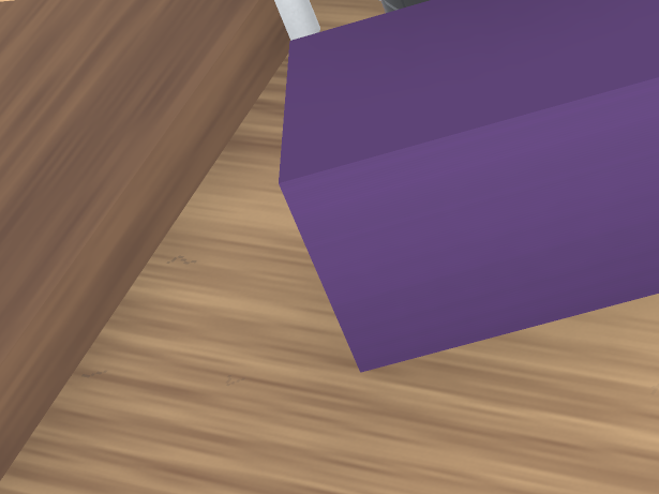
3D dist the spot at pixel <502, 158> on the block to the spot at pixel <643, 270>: 3.5 centimetres
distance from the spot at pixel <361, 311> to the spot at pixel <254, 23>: 12.1 centimetres
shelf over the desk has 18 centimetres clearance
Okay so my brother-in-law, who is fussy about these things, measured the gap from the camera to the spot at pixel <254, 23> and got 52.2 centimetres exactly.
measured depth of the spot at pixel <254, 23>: 52.2 centimetres
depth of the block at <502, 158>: 40.1 centimetres
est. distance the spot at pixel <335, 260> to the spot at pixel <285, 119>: 2.8 centimetres
